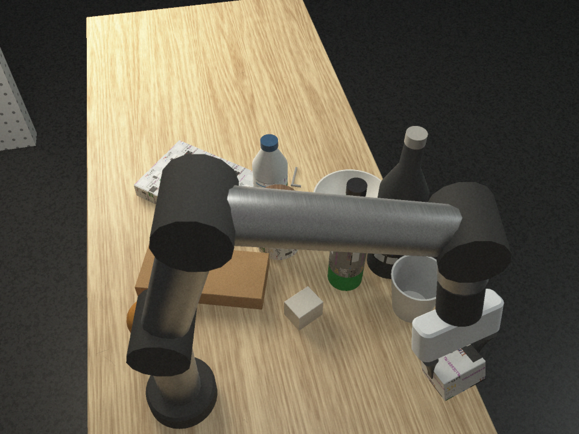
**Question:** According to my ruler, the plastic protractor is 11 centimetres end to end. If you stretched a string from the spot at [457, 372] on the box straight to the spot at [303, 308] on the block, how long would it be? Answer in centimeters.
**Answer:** Roughly 26.2 cm

